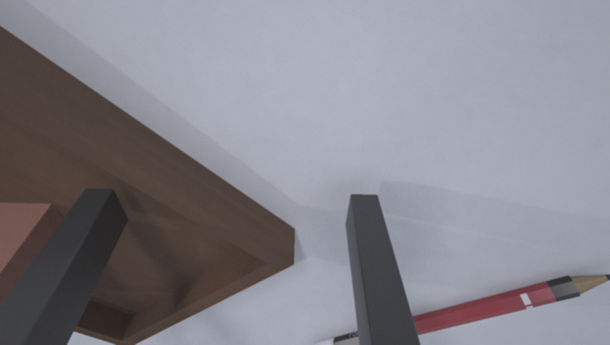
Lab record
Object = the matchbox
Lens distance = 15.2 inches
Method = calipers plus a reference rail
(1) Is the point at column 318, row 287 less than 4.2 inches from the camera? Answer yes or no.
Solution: no
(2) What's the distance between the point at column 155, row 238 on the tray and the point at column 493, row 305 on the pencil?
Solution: 5.6 inches
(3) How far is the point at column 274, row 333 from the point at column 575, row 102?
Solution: 6.4 inches
